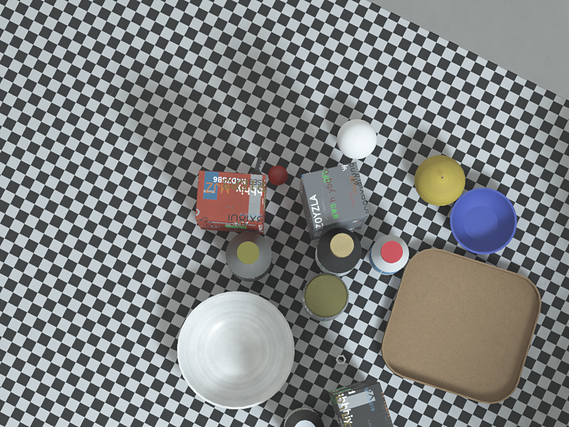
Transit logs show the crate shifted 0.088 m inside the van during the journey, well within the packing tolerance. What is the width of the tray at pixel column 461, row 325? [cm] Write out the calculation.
Distance from the camera ≈ 218.9 cm
Edge pixels: (393, 304), (529, 347)
Size in pixels = √((529 − 393)² + (347 − 304)²) = 143 px
Focal length ≈ 1540 px
Actual size = distance from the camera × size in pixels ÷ focal length = 218.9 × 143 ÷ 1540 = 20.3 cm
